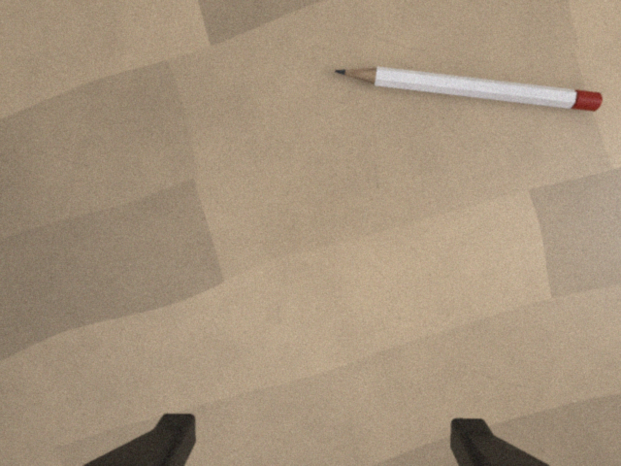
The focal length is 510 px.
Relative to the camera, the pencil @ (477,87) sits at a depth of 21.7 centimetres.
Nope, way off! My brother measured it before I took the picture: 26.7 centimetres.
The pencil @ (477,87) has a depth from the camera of 26.7 centimetres.
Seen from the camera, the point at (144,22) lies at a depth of 27.9 centimetres.
